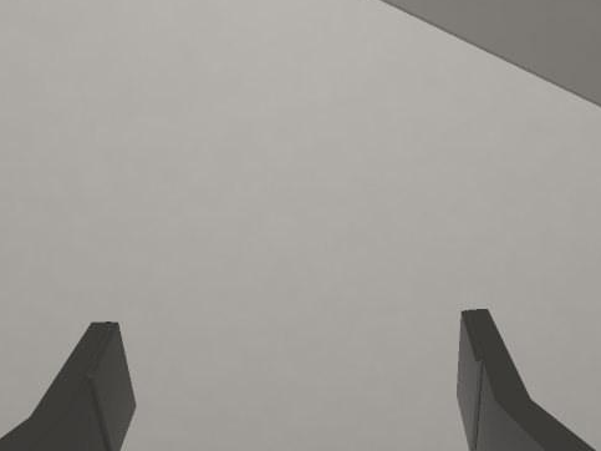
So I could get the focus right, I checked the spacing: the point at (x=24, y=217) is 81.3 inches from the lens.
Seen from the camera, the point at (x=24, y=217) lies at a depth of 81.3 inches.
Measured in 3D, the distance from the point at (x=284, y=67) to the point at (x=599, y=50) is 53.2 inches.
